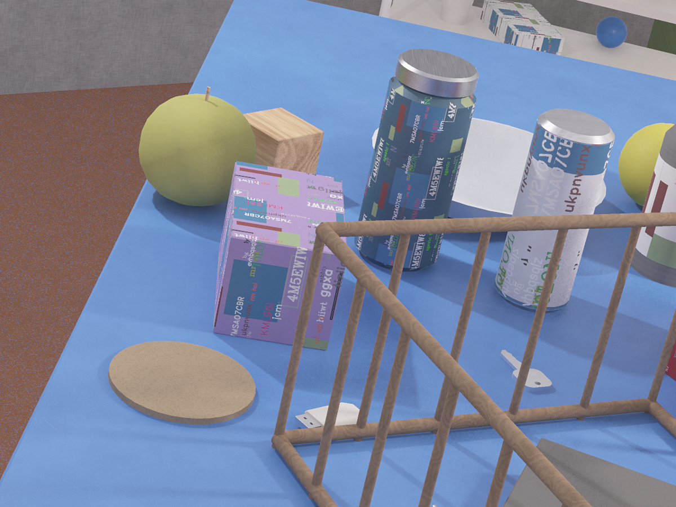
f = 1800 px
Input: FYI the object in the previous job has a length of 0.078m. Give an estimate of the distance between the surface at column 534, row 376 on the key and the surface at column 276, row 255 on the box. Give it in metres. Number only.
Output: 0.186
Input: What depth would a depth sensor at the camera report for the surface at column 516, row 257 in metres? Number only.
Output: 1.228
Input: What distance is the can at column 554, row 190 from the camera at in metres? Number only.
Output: 1.198
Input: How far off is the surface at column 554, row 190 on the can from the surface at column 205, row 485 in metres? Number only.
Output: 0.355
